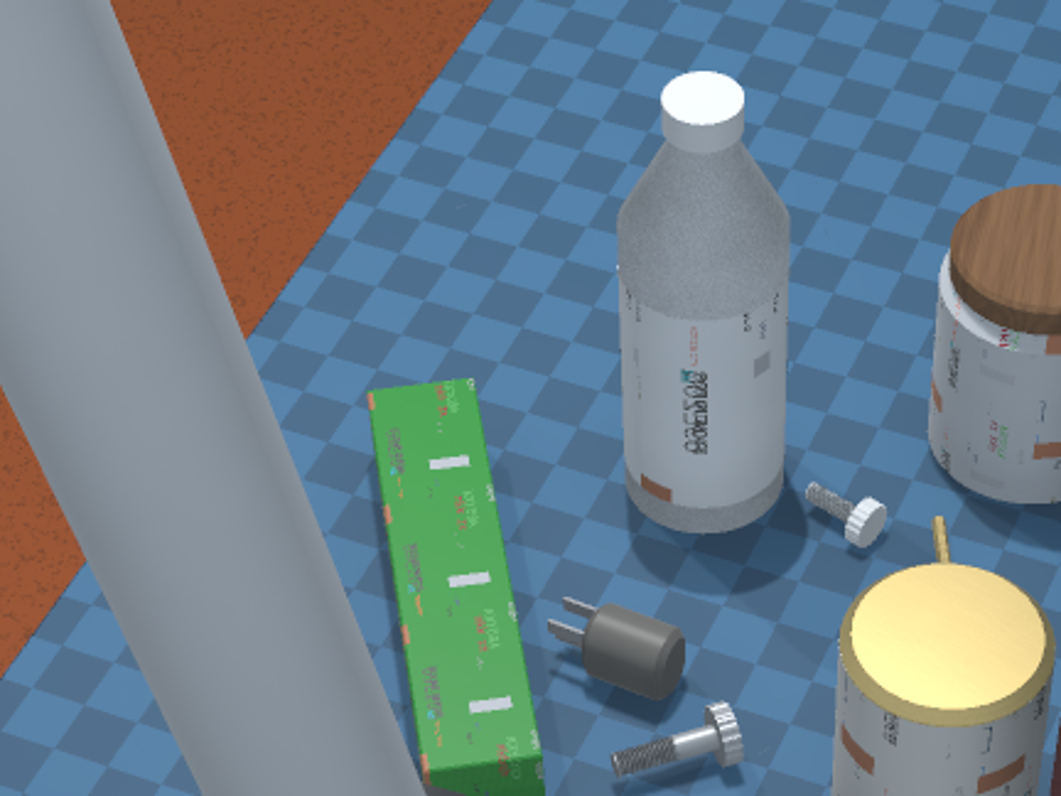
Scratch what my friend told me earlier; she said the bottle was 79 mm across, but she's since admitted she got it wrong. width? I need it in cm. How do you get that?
Depth ≈ 113.3 cm
Endpoints: (620, 302), (787, 302)
Apparent span = 787 − 620 = 167 px
Focal length ≈ 3010 px
Physical span = depth × apparent span / focal length = 113.3 × 167 / 3010 = 6.3 cm
